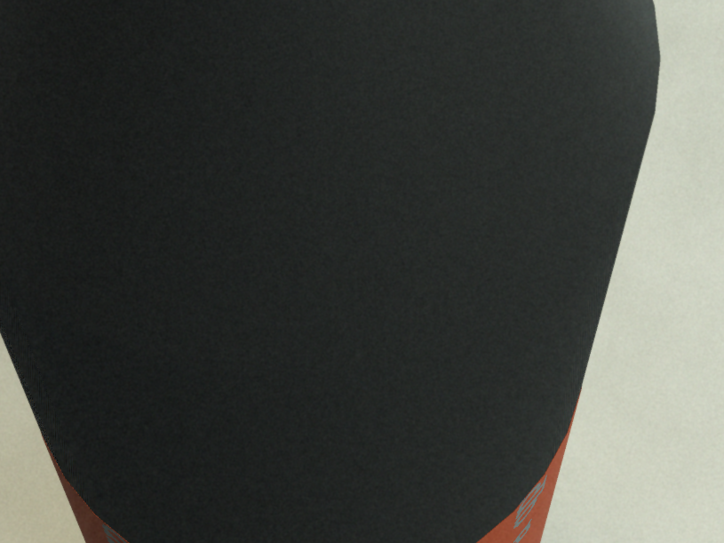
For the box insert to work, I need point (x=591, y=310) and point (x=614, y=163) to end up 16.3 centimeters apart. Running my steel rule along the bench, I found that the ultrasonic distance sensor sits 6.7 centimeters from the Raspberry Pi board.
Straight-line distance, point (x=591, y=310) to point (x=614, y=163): 3.2 centimeters.
